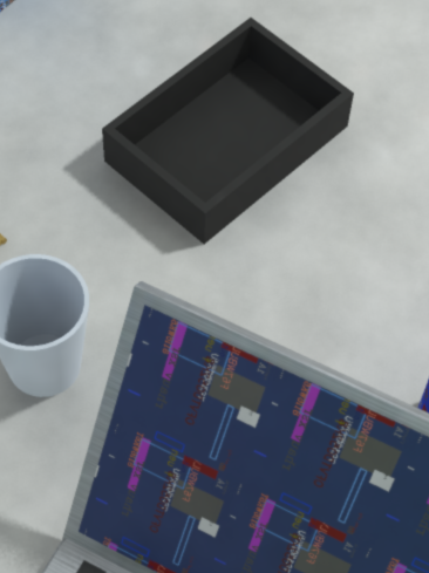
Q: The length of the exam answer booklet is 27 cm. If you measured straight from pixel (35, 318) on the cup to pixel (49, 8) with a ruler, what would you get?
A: around 30.8 cm
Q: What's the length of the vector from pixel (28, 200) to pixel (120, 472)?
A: around 26.9 cm
